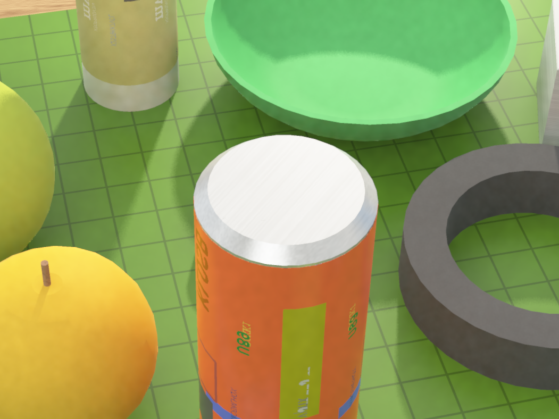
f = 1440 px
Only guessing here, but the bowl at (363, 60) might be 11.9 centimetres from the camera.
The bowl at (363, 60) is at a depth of 65.9 centimetres.
